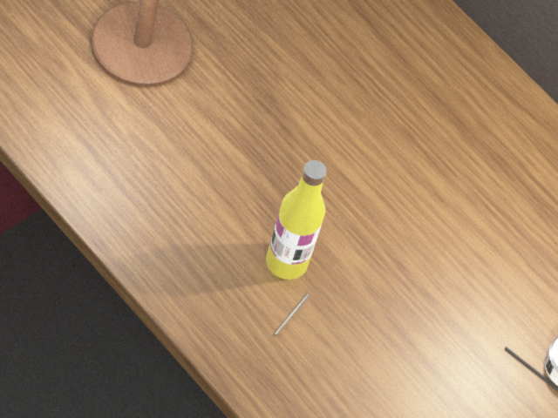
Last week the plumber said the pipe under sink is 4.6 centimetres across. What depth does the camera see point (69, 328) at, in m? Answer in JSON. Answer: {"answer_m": 4.12}
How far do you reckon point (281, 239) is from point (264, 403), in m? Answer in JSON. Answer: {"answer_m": 0.23}
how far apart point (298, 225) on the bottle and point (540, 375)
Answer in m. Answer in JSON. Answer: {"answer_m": 0.41}
